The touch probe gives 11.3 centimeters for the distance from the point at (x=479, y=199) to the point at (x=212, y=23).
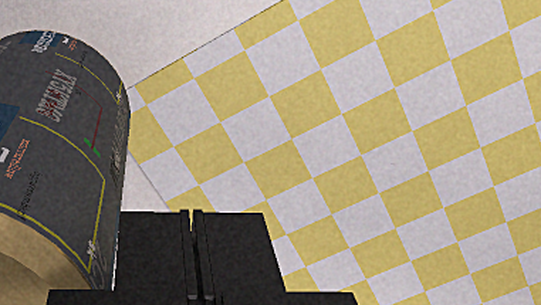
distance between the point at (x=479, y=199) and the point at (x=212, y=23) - 11.3 centimeters
